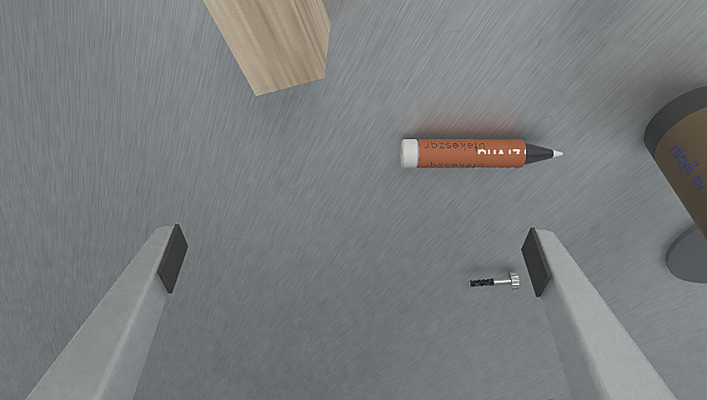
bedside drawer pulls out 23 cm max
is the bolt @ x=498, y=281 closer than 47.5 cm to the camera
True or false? True.
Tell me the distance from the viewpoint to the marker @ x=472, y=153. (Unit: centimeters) 25.2
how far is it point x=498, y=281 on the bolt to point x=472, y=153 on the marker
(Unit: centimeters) 15
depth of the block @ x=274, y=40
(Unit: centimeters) 17
